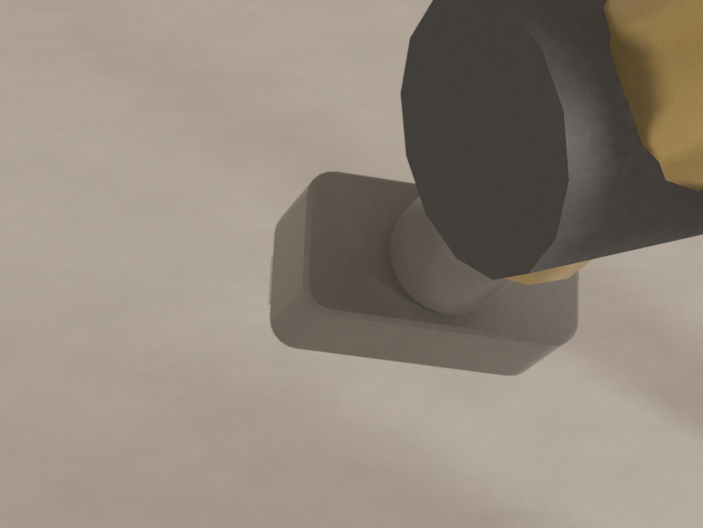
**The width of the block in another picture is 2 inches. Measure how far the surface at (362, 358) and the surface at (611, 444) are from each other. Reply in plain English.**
About 6.2 inches, straight-line.

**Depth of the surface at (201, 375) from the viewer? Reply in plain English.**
I'd estimate 47 inches.

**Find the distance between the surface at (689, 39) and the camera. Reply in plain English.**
23.8 inches, roughly.

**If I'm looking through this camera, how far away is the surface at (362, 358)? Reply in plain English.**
That's 48 inches.

